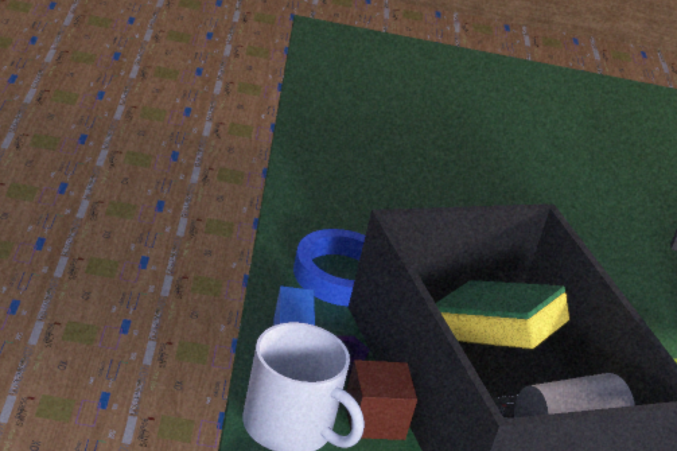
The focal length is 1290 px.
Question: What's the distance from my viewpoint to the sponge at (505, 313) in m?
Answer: 1.174

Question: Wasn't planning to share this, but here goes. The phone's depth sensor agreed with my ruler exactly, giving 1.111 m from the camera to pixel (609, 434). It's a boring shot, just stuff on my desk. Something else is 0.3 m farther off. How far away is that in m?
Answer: 1.411

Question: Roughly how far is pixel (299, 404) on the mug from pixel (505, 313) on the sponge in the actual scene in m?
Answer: 0.228

